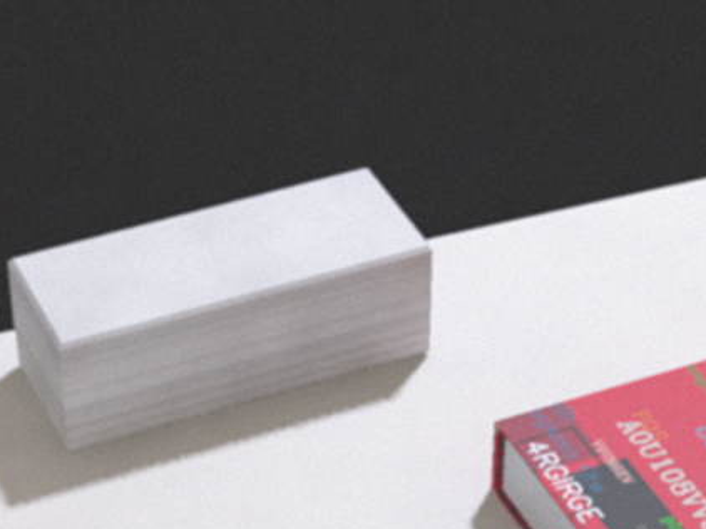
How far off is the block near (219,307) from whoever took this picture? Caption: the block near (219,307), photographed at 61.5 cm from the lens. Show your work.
Depth ≈ 61.5 cm, as given
No estimate is needed, so the answer is 61.5 cm.
